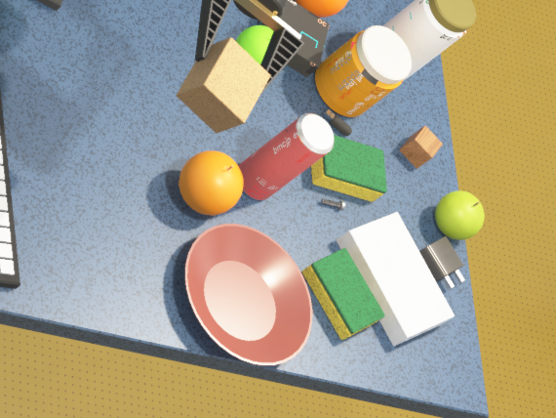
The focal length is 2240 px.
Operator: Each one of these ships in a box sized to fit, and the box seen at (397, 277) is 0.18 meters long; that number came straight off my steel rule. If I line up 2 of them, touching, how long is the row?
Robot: 0.36 meters
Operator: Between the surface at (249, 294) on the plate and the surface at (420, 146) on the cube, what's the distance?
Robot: approx. 0.45 meters
